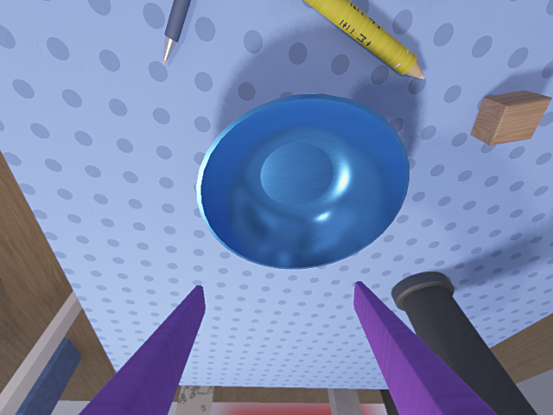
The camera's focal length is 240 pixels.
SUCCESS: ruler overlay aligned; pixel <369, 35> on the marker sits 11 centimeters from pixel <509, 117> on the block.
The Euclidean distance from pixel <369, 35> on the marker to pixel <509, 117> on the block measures 11 centimeters.
